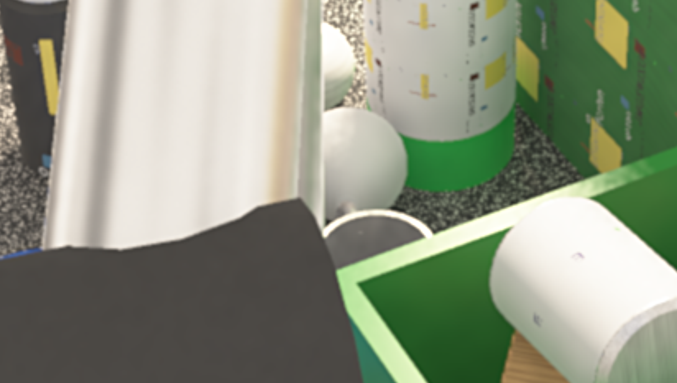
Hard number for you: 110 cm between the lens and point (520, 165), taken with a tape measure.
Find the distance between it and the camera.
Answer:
110 cm
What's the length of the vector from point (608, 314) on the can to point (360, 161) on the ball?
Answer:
20.3 cm
